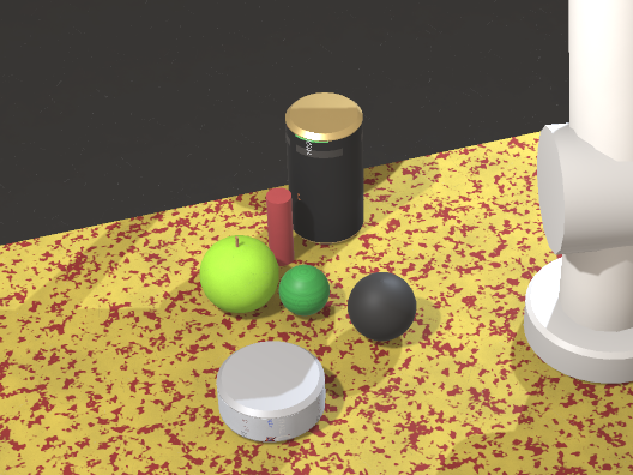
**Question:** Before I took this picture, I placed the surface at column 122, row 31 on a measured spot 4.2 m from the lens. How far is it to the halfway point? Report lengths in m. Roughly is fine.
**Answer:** 2.1 m

